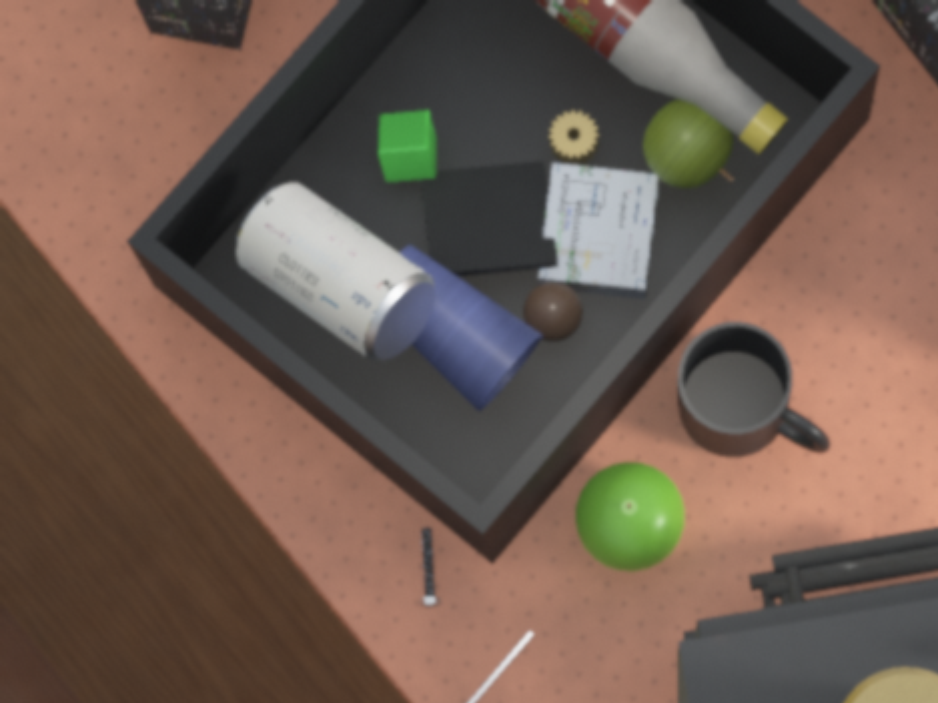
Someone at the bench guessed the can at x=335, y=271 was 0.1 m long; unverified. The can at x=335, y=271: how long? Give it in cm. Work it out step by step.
Depth ≈ 218.9 cm
Endpoints: (251, 211), (419, 331)
Size in the image = √((419 − 251)² + (331 − 211)²) = 206 px
Focal length ≈ 3410 px
Physical size = depth × size in the image / focal length = 218.9 × 206 / 3410 = 13.2 cm
